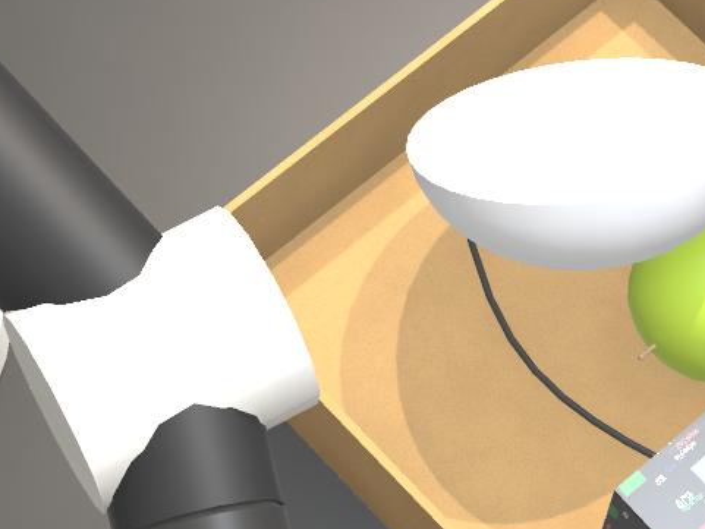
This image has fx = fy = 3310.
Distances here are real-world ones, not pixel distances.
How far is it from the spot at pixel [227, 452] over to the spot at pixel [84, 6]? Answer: Somewhere around 1.5 feet.
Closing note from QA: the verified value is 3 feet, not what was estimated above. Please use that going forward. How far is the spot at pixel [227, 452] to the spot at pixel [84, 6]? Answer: Straight line: 3 feet.
